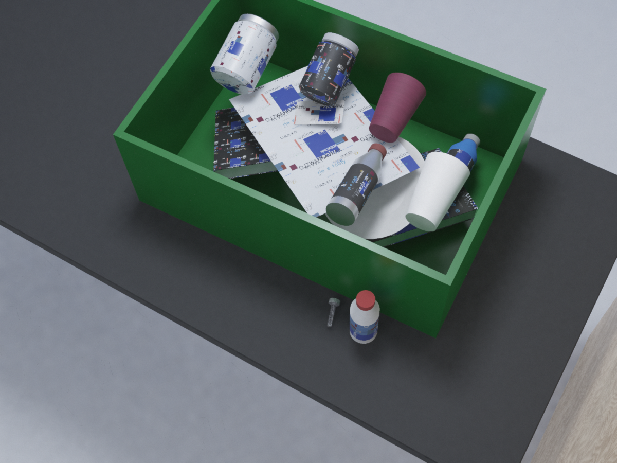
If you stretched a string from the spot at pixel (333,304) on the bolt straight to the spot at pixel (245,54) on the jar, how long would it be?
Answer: 0.46 m
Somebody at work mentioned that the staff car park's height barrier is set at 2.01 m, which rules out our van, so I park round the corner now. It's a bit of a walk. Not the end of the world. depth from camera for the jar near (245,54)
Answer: 1.53 m
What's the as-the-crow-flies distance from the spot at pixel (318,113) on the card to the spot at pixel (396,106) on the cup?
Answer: 0.14 m
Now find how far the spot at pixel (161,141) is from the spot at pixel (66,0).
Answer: 0.49 m
